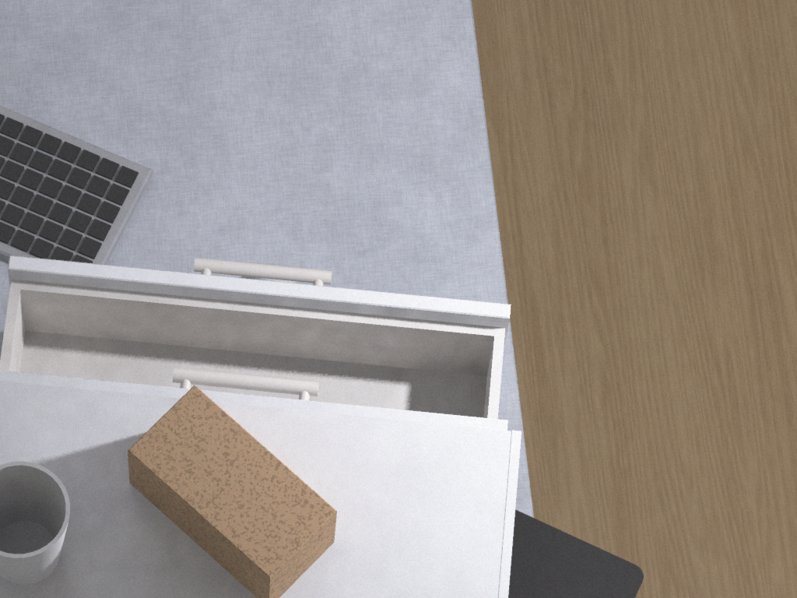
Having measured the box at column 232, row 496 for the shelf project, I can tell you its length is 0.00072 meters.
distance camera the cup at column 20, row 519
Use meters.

Around 2.71 meters.

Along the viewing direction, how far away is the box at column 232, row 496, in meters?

Around 2.65 meters.

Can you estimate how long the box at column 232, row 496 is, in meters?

That 0.00072 meters doesn't fit this picture. I'd estimate 0.15 meters.

